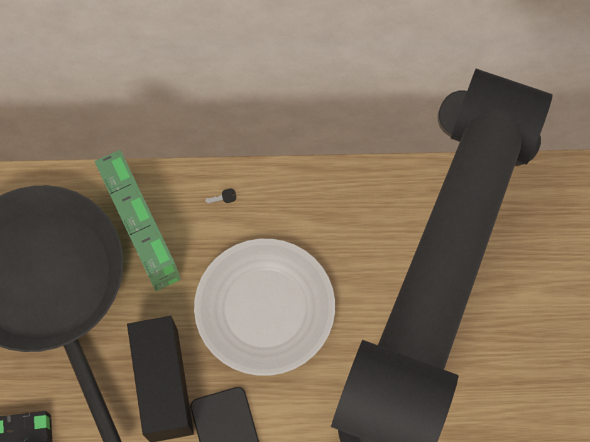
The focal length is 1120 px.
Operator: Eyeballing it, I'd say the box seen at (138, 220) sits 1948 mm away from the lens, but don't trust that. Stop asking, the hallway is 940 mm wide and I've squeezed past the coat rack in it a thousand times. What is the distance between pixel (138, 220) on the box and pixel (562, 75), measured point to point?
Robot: 758 mm
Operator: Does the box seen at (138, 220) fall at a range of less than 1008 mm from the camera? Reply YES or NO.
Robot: NO
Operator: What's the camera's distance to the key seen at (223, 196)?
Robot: 1624 mm
